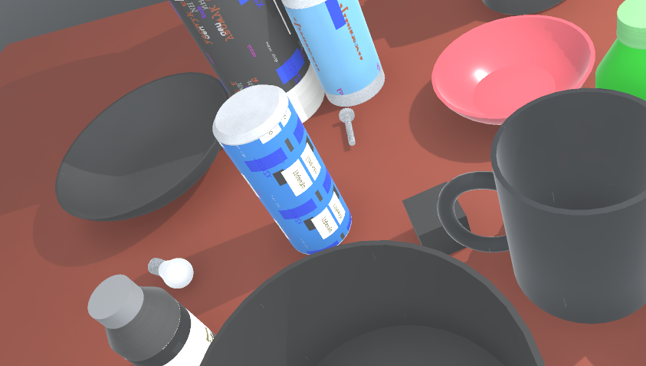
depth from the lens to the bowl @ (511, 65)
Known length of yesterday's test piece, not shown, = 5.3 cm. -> 47.3 cm.
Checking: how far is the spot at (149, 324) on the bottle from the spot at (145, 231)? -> 19.5 cm.
